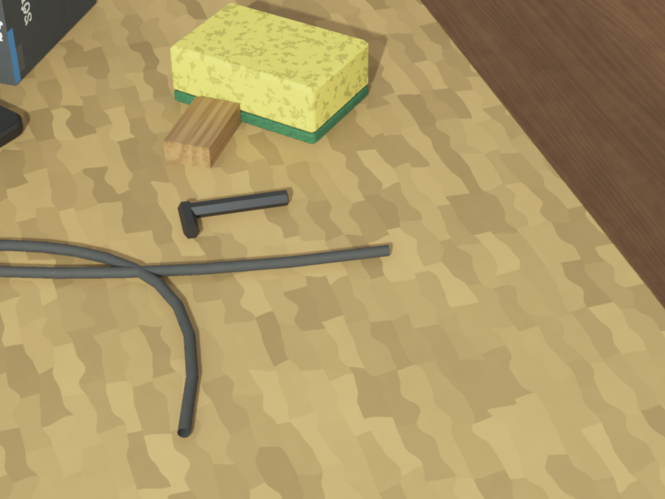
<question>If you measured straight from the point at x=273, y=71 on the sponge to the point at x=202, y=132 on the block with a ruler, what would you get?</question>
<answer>approximately 46 millimeters</answer>
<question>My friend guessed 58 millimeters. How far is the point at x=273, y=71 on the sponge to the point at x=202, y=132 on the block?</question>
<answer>approximately 46 millimeters</answer>
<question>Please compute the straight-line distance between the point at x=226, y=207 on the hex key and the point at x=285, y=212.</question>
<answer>approximately 27 millimeters</answer>
